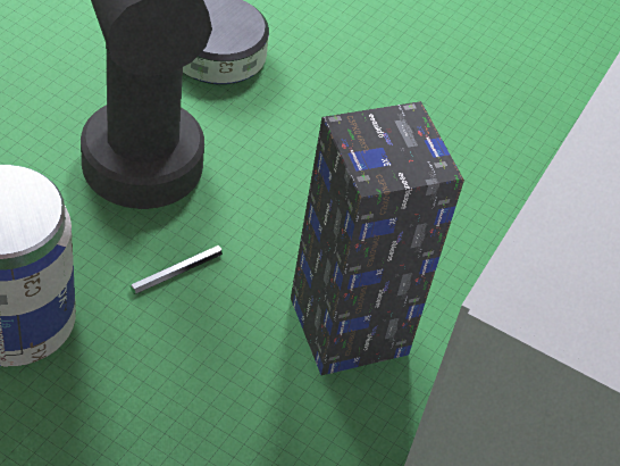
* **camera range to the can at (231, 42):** 99.3 centimetres
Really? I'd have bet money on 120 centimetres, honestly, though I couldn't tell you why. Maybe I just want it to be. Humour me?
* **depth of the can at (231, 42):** 99.3 centimetres
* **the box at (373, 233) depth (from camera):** 72.1 centimetres
